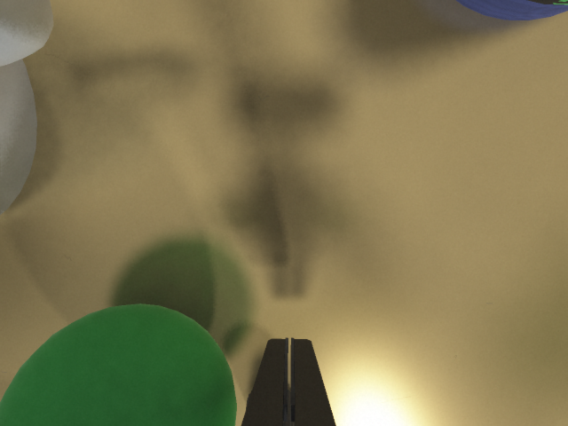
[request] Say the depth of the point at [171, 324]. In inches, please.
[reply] 3.6 inches
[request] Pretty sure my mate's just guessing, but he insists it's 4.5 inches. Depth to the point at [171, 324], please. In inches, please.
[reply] 3.6 inches
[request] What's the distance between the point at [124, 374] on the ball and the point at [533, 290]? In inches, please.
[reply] 4.7 inches
